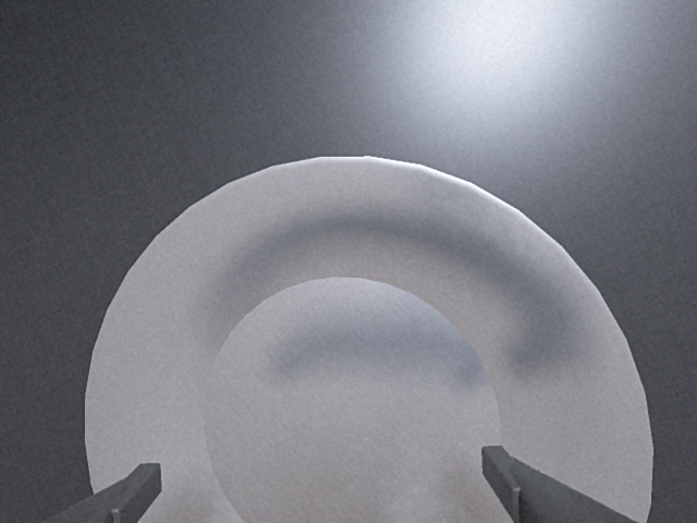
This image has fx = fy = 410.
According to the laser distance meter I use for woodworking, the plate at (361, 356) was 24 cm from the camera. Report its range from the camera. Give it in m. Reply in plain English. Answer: The depth is 0.24 meters.
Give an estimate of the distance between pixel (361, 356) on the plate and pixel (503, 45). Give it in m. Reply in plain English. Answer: Straight line: 0.193 meters.
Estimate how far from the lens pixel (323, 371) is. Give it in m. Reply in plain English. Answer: 0.244 meters from the camera.
